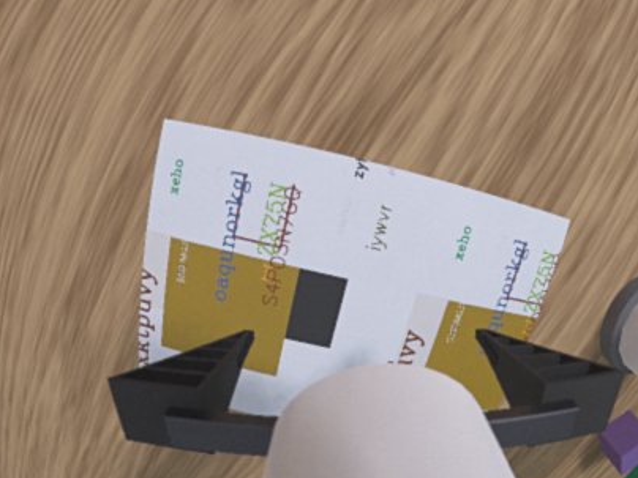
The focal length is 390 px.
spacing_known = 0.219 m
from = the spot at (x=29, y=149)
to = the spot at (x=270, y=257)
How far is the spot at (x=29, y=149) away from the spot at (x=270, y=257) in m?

0.219

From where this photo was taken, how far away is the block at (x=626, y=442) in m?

0.256

